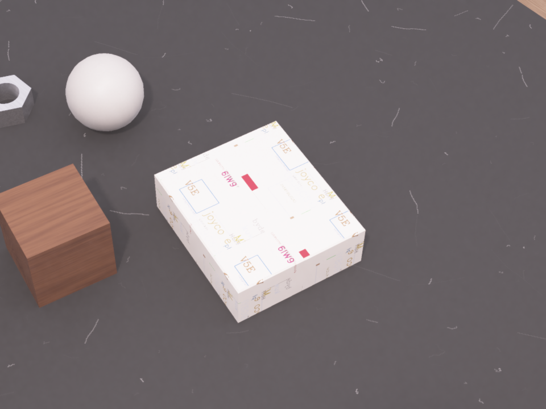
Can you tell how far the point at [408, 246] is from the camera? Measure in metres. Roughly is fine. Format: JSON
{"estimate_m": 0.6}

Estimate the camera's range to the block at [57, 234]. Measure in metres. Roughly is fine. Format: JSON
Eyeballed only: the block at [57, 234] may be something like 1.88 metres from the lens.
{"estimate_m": 0.55}

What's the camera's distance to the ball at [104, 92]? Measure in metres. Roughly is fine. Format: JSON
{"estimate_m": 0.61}

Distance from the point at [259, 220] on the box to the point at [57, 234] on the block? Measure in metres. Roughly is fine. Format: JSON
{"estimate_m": 0.1}

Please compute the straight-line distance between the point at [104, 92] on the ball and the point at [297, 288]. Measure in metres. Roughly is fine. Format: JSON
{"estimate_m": 0.15}

